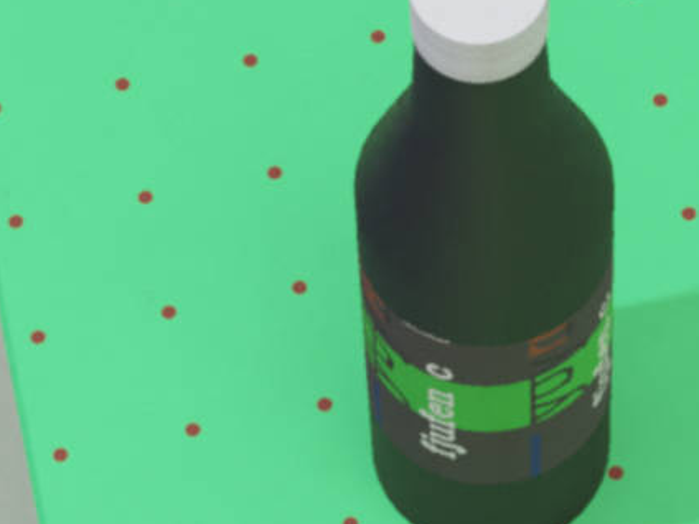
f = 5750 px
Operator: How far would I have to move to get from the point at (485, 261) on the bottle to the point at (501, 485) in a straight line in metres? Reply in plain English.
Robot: Straight line: 0.11 meters.
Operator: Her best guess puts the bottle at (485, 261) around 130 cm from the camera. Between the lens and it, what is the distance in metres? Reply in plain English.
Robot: About 1.29 meters.
